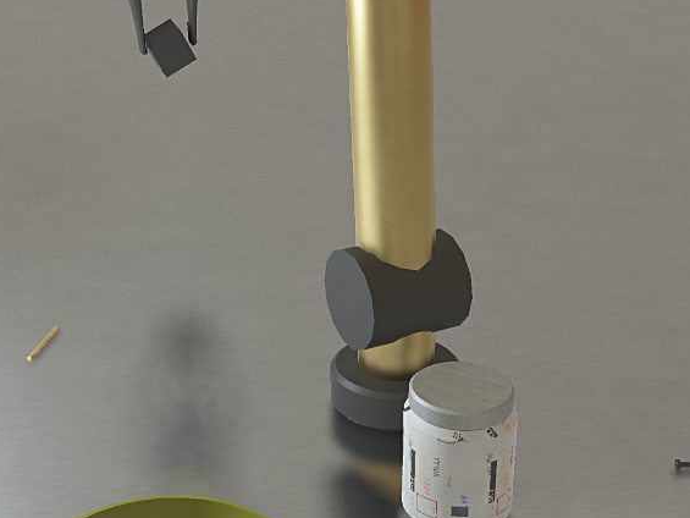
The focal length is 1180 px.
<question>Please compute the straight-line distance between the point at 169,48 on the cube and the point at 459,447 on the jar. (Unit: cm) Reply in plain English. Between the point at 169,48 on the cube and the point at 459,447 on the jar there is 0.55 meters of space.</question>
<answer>It's 55 cm, as stated.</answer>
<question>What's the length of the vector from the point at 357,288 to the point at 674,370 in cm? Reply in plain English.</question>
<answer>25 cm</answer>
